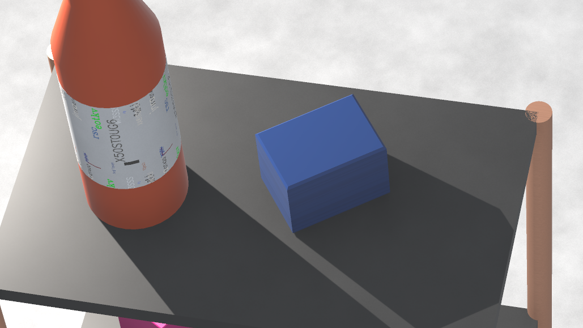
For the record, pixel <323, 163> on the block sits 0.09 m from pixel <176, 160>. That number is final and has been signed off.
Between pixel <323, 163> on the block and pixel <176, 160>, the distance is 0.09 m.
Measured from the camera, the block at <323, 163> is 1.64 m away.
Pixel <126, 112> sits 1.59 m from the camera.
